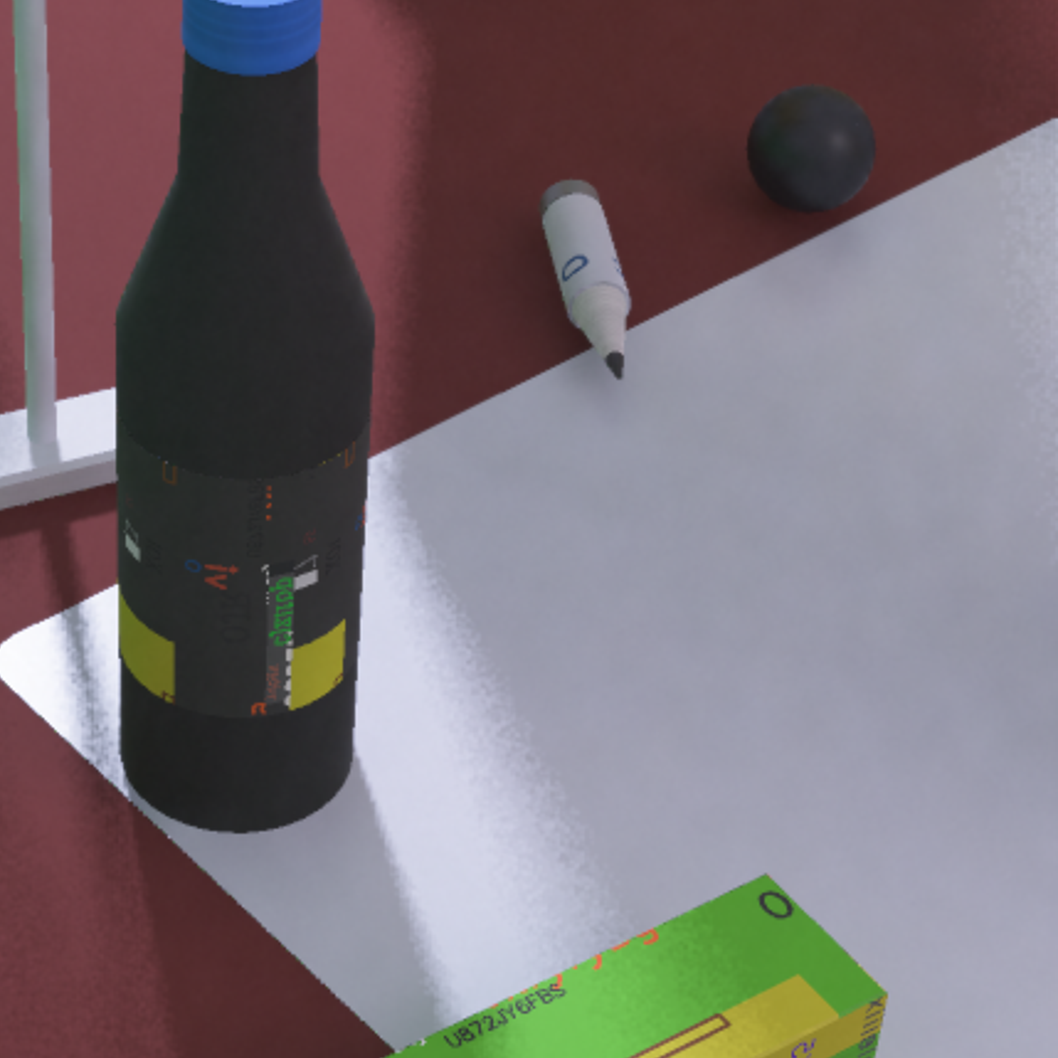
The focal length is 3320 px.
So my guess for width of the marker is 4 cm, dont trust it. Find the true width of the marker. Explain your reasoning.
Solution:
Distance from the camera ≈ 98.7 cm
Edges: (563, 288), (620, 271)
Apparent size = √((620 − 563)² + (288 − 271)²) = 59 px
Actual size = distance from the camera × apparent size / focal length = 98.7 × 59 / 3320 = 1.8 cm
